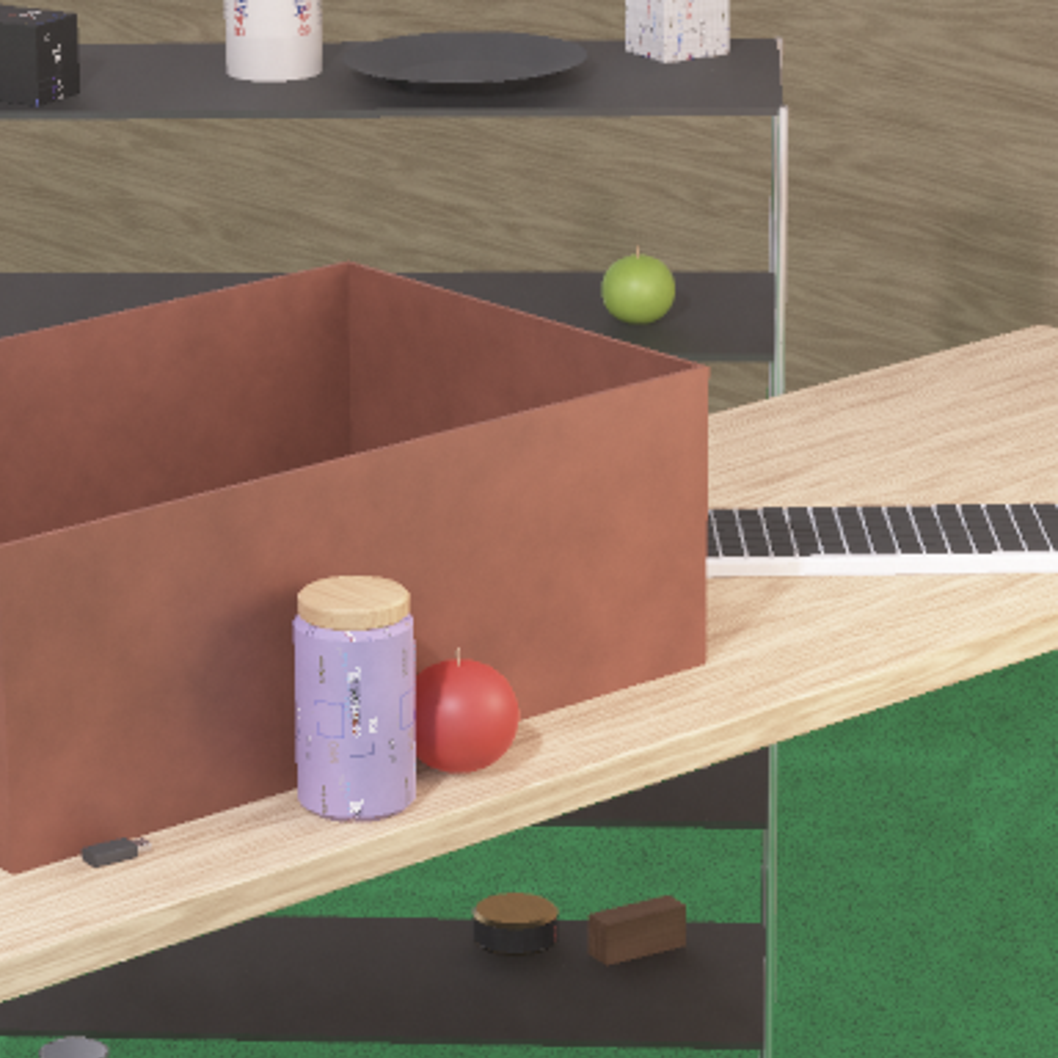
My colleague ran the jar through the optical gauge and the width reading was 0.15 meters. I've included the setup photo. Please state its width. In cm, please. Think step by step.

Physical size = 15.0 cm (from the question)
No estimate is needed, so the answer is 15.0 cm.
